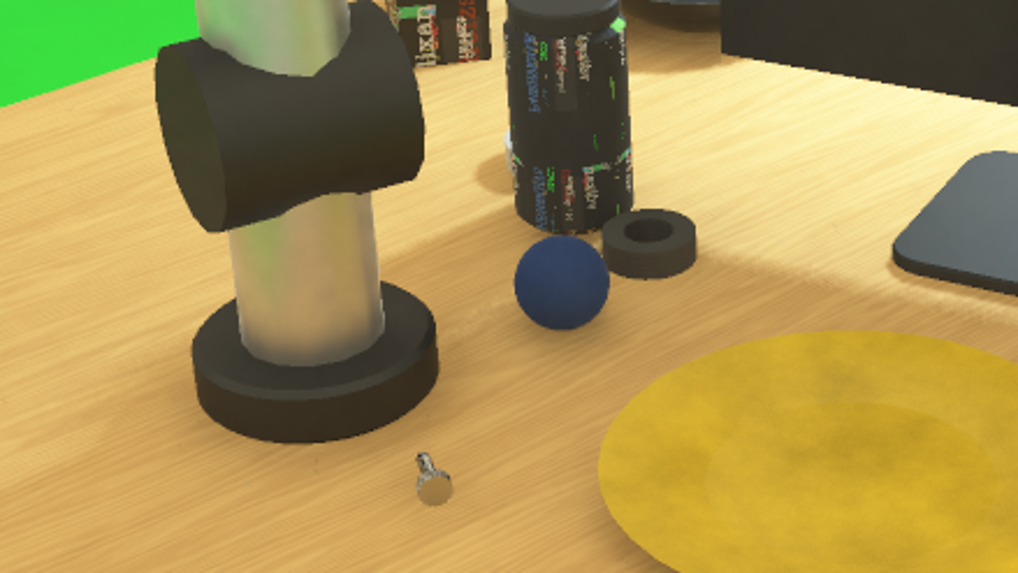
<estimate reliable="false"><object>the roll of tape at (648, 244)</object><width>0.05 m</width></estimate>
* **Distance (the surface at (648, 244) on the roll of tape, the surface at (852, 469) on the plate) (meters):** 0.26
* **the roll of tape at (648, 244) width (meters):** 0.06
